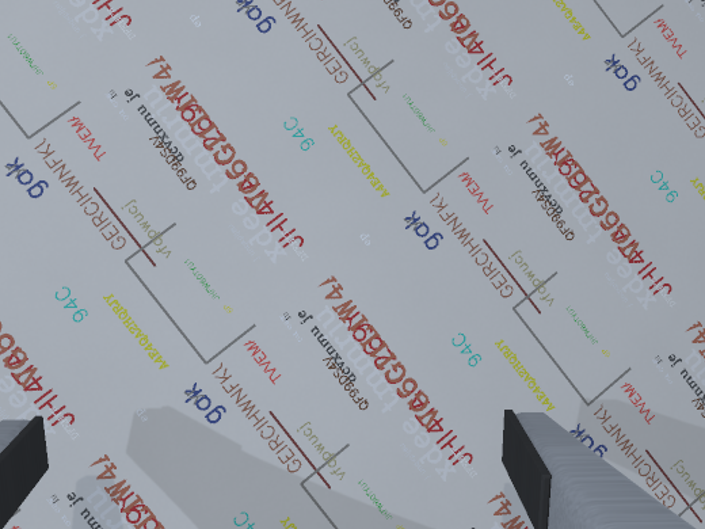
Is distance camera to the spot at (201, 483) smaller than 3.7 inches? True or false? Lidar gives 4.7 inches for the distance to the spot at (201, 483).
False
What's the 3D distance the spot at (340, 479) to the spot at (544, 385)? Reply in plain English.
1.6 inches
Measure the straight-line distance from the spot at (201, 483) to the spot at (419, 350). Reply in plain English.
It comes to 1.8 inches.
